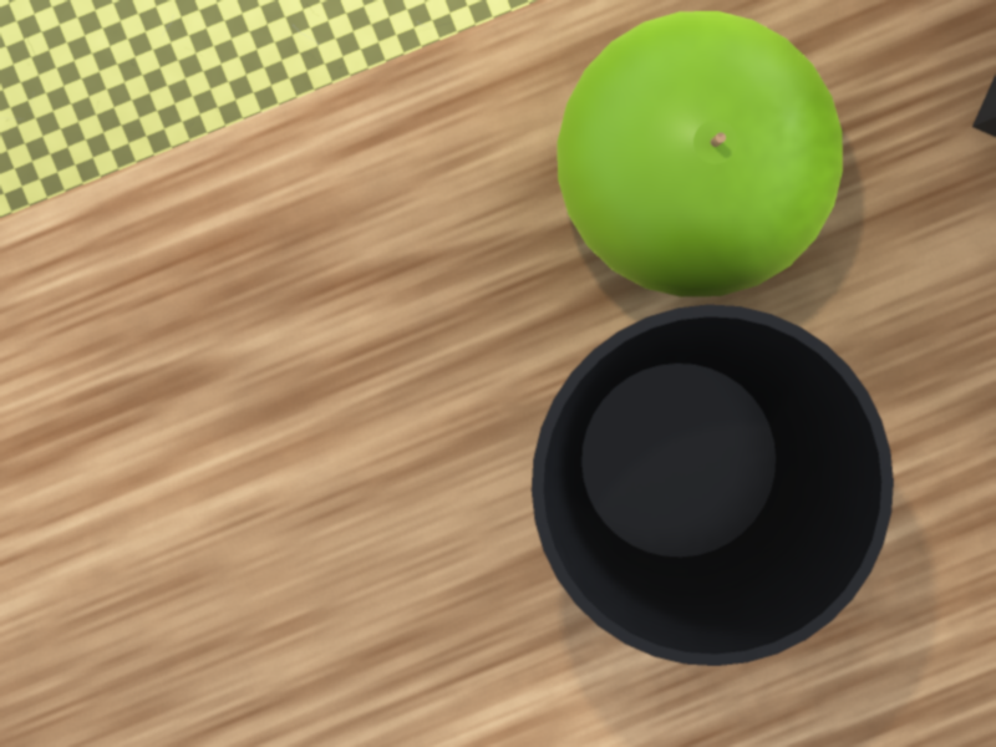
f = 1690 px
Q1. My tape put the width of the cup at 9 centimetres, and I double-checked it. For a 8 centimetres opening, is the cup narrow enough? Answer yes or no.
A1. No

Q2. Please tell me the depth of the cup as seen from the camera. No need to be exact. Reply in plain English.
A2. The range from the camera to the cup is 50 centimetres.

